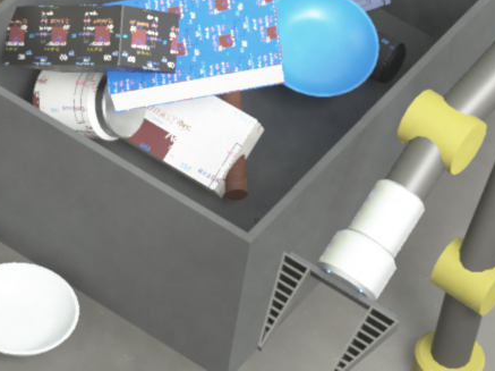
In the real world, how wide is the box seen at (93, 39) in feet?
0.2 ft
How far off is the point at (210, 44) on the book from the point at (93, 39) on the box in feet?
0.5 ft
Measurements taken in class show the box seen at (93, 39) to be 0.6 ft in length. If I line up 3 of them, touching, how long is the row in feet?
1.8 ft
